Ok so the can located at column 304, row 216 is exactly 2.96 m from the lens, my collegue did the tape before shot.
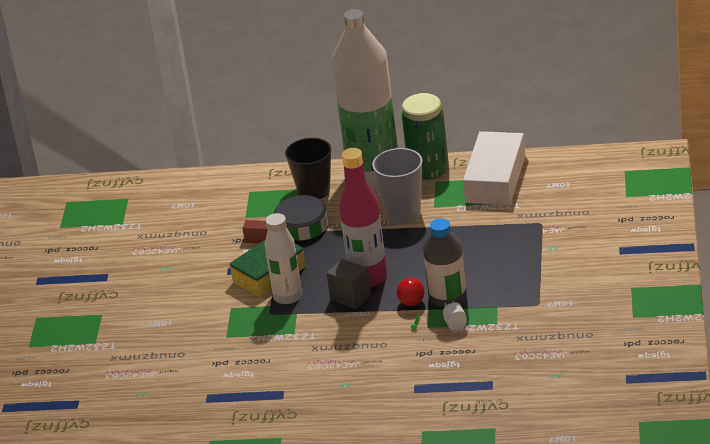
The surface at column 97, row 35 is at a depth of 4.67 m.
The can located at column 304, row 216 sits 2.96 m from the camera.
